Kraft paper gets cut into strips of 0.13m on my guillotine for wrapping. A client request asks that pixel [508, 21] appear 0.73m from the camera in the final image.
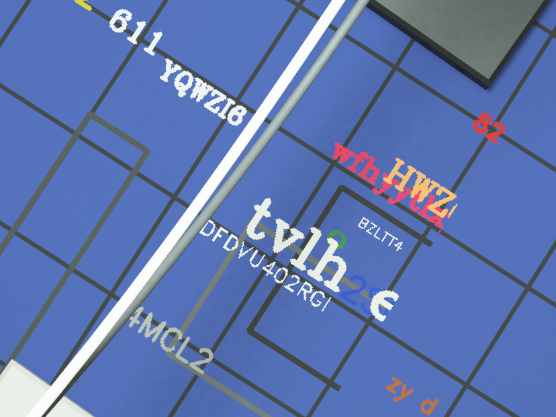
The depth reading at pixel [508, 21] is 0.853m.
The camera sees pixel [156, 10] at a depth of 0.866m.
